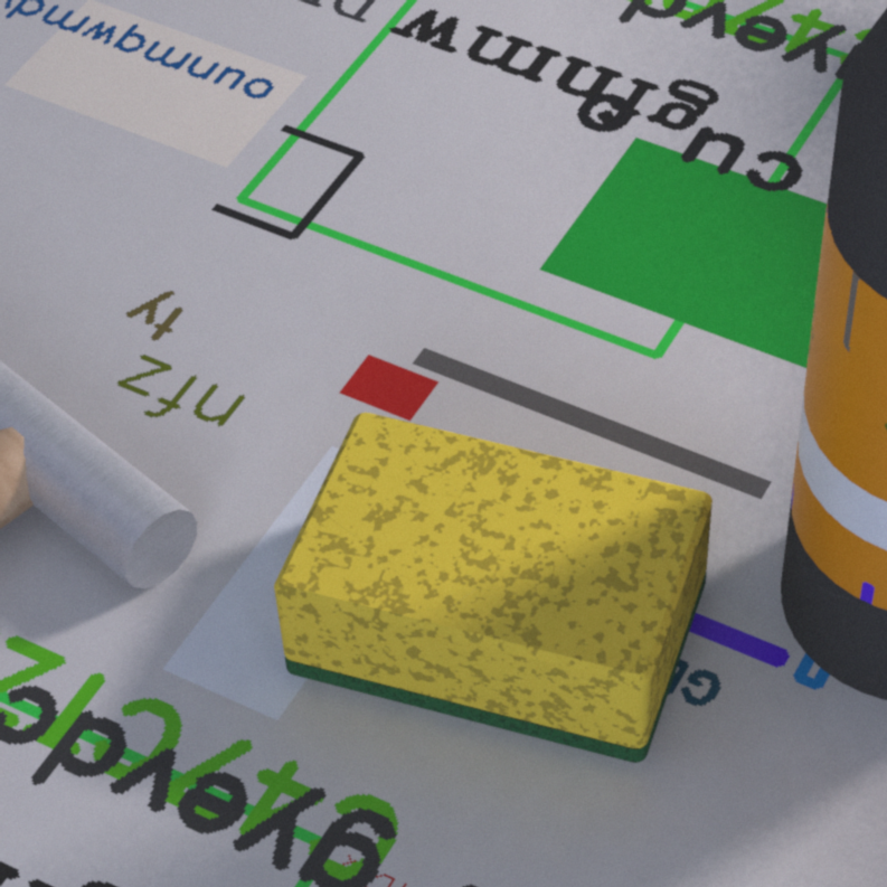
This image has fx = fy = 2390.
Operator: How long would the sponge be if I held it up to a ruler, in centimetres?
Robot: About 11 cm.
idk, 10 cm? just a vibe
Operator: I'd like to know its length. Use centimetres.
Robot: About 11 cm.
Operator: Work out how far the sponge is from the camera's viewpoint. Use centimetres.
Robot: About 64 cm.
